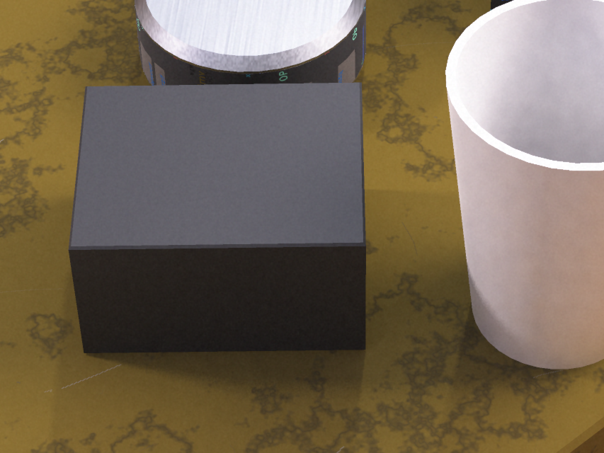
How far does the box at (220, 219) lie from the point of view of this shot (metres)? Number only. 0.674
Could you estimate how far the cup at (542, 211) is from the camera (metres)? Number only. 0.63
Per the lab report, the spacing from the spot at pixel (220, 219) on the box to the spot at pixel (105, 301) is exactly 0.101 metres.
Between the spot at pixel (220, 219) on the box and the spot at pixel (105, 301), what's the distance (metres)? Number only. 0.101
